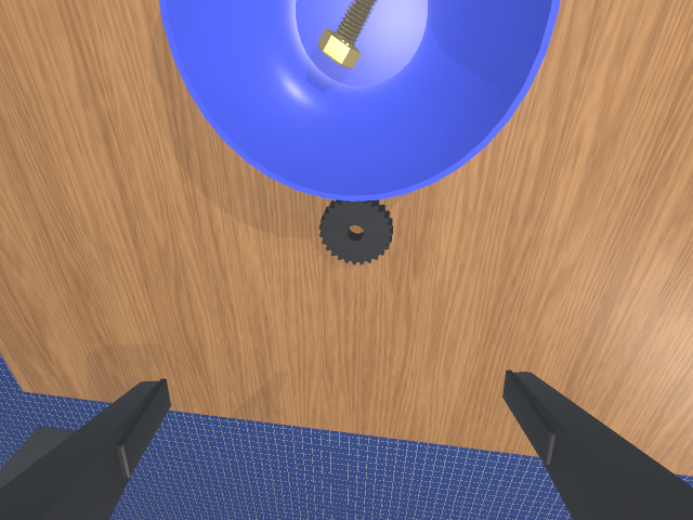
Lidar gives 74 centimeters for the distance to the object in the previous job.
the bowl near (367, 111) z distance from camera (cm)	23
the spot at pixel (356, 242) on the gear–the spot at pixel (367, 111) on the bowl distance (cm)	8
